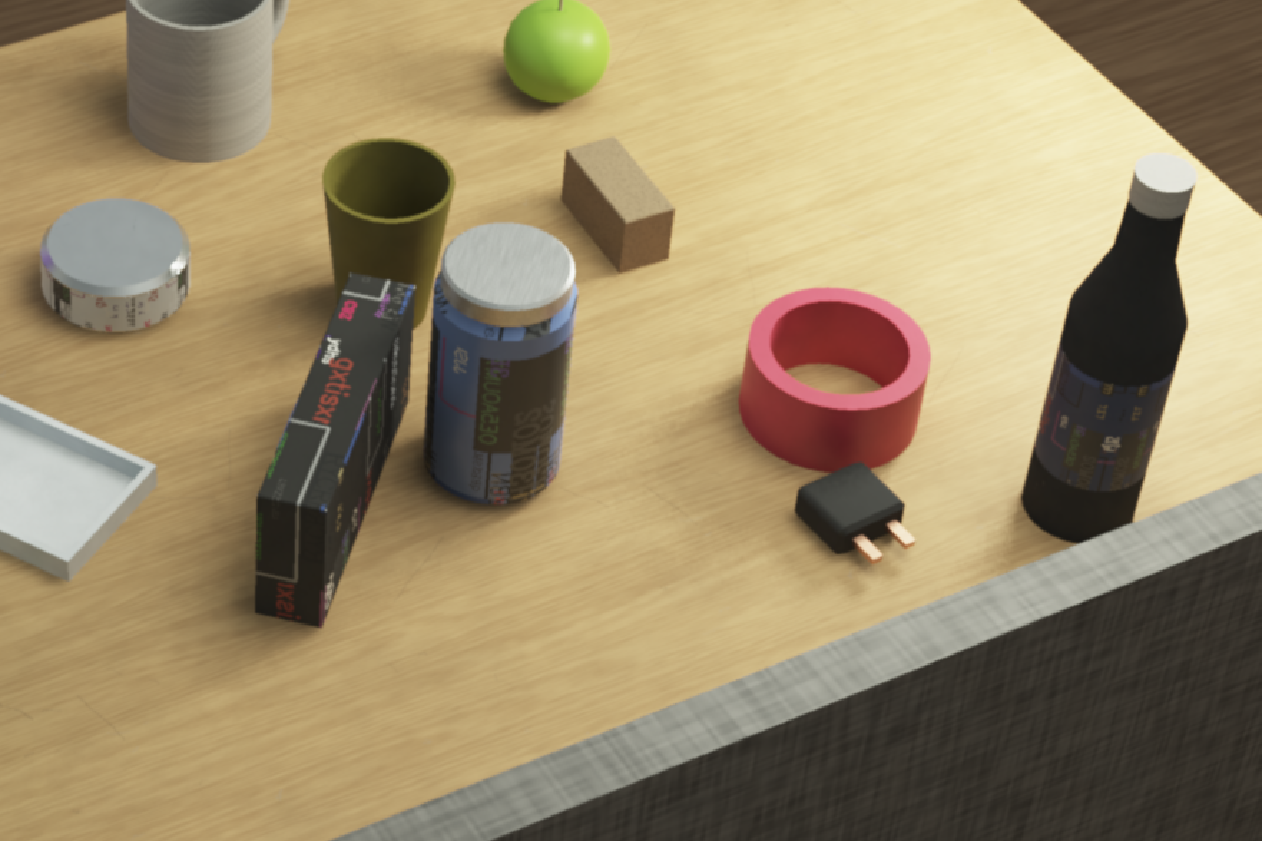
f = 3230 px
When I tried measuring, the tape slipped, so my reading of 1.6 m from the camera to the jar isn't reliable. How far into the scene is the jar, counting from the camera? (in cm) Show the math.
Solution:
Actual size ≈ 7.3 cm
Opposite edges: (428, 358), (569, 367)
Apparent size = √((569 − 428)² + (367 − 358)²) = 141 px
Depth = focal length × actual size / apparent size = 3230 × 7.3 / 141 = 167.2 cm
